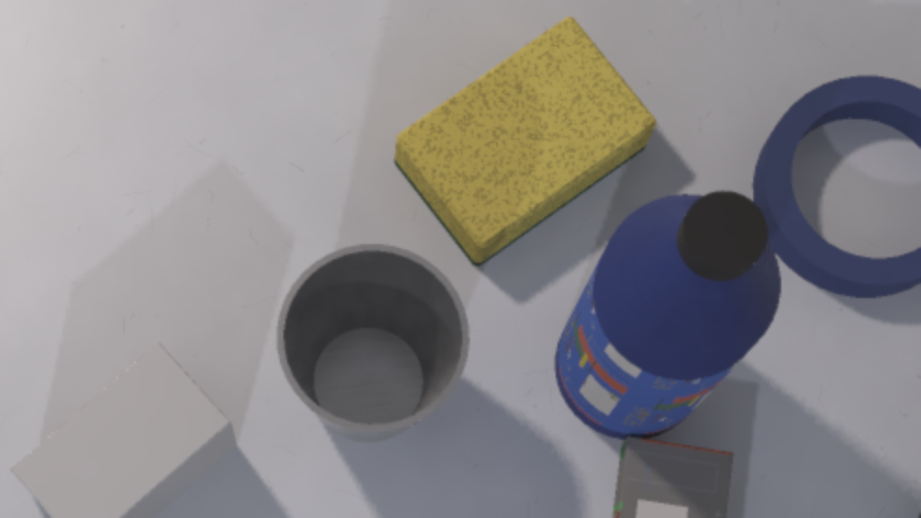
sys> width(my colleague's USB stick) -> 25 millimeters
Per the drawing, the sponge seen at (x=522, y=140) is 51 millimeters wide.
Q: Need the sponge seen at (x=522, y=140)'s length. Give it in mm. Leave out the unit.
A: 77
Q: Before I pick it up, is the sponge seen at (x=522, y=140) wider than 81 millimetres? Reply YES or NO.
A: NO.
